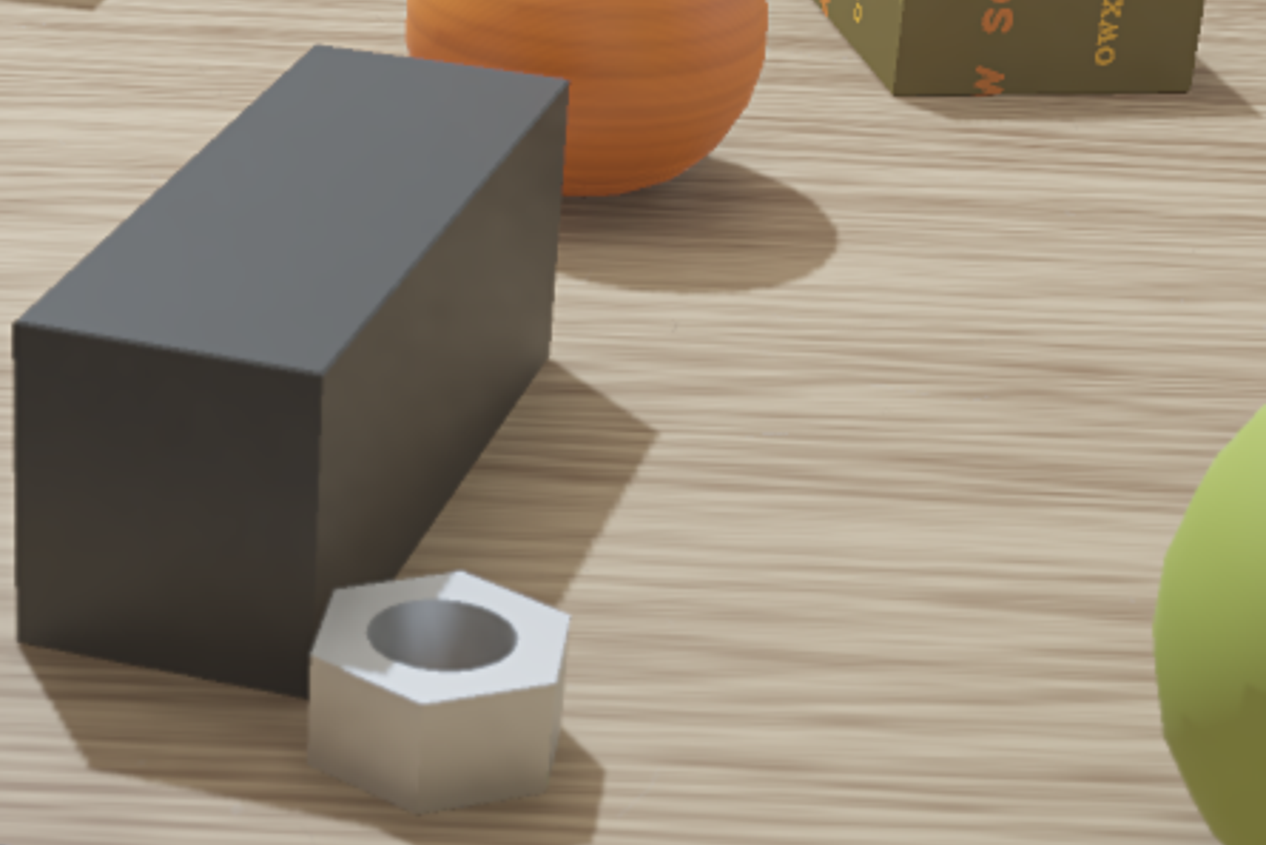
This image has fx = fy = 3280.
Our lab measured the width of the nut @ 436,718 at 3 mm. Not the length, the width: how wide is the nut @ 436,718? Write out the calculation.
3 mm can't be right, so I'll go by the picture.
Depth ≈ 42.8 cm
Edges: (310, 688), (563, 699)
Size in pixels = √((563 − 310)² + (699 − 688)²) = 253 px
Physical size = depth × size in pixels ÷ focal length = 42.8 × 253 ÷ 3280 = 3.3 cm
